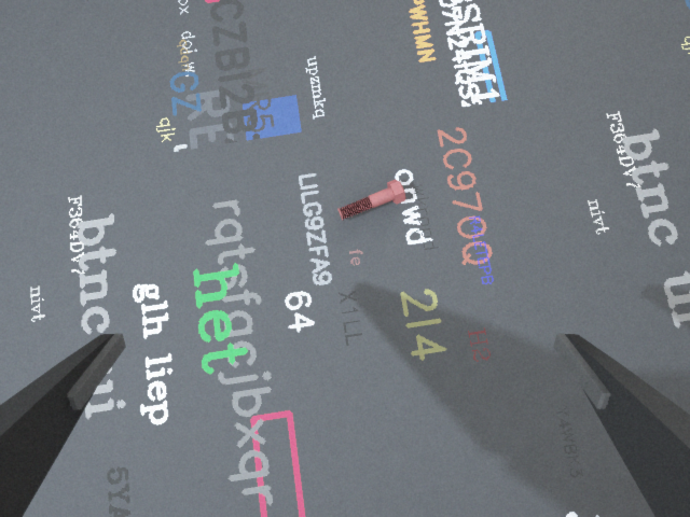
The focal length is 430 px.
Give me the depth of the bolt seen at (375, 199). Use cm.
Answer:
18.7 centimetres
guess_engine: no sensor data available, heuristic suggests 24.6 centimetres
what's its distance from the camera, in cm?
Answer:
18.7 centimetres
